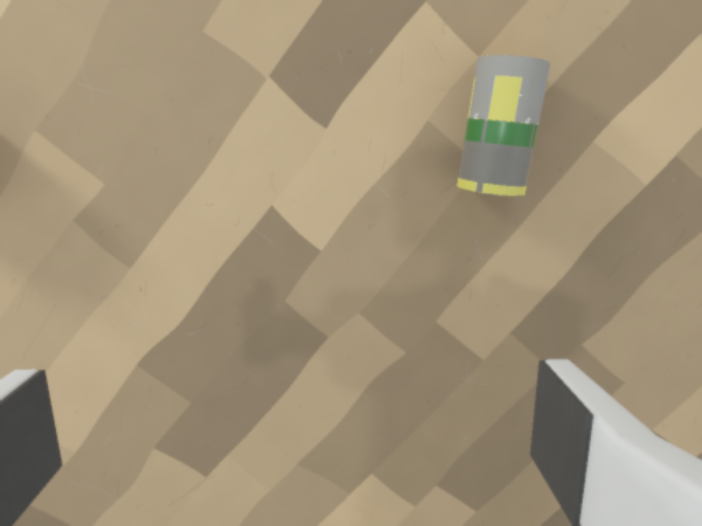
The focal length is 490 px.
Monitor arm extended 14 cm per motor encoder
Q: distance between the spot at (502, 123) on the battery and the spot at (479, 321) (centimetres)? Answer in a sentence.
A straight line from the spot at (502, 123) on the battery to the spot at (479, 321) would be 11.5 cm long.
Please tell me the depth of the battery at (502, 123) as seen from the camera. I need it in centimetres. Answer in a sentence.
The battery at (502, 123) has a depth from the camera of 22.2 cm.
